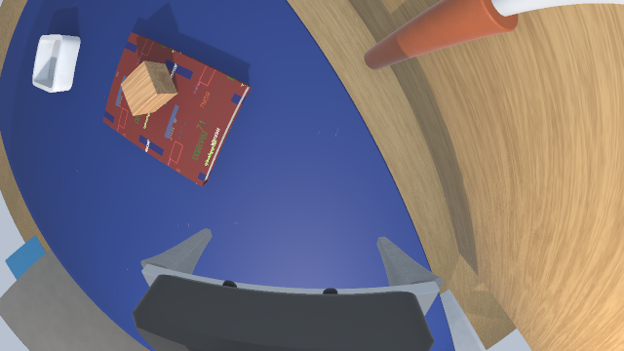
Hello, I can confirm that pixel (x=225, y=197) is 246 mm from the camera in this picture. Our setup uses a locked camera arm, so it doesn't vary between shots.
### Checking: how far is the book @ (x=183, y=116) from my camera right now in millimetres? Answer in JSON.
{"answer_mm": 197}

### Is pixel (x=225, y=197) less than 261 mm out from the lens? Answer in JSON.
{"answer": true}

